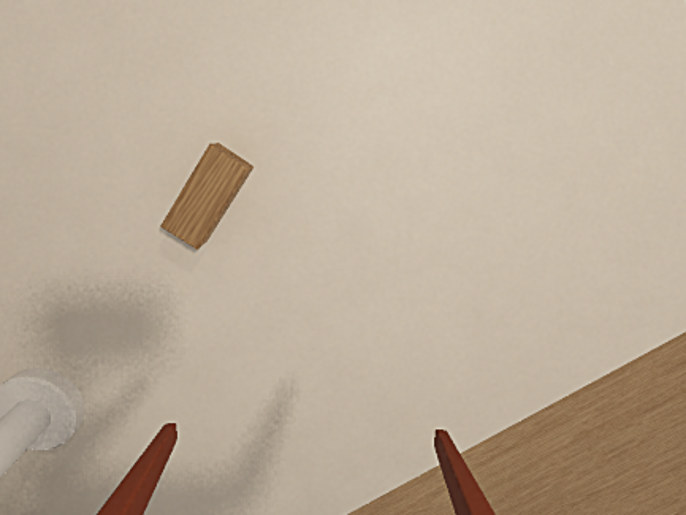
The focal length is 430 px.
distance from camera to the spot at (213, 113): 38.8 centimetres
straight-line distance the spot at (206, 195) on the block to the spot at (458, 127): 23.7 centimetres
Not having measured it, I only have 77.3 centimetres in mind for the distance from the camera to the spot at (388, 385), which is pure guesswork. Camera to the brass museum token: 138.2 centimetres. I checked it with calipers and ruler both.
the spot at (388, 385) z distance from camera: 47.5 centimetres
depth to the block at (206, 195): 37.4 centimetres
